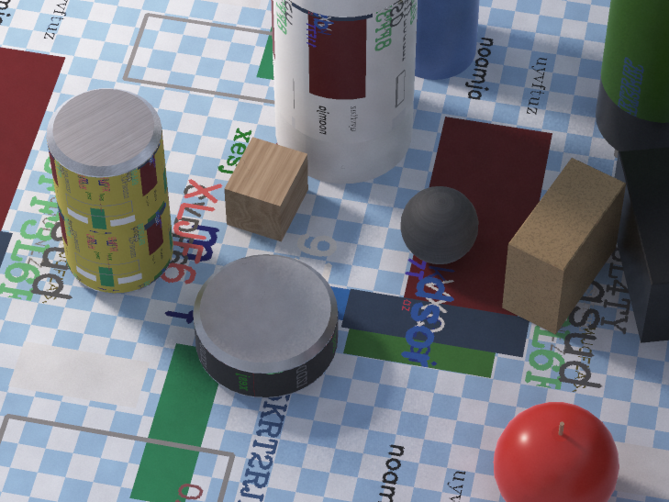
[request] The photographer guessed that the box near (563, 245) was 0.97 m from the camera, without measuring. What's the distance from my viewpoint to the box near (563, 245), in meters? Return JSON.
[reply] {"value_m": 1.32}
